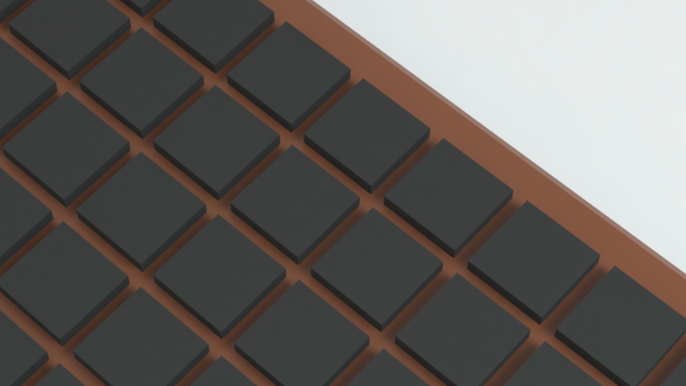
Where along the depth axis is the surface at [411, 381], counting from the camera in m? 0.275m
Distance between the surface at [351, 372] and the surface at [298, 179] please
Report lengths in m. 0.037m
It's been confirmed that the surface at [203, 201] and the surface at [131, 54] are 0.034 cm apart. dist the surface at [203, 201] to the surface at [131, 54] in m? 0.034 cm can't be right. It looks like about 0.034m.
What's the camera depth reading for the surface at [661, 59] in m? 0.328m
